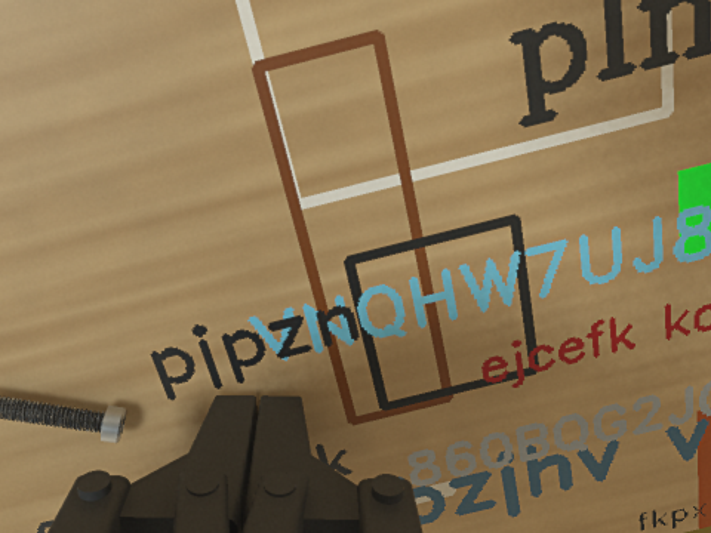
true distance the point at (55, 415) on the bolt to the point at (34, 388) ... 0.7 cm
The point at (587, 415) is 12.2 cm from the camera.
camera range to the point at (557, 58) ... 9.6 cm
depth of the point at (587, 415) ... 12.2 cm
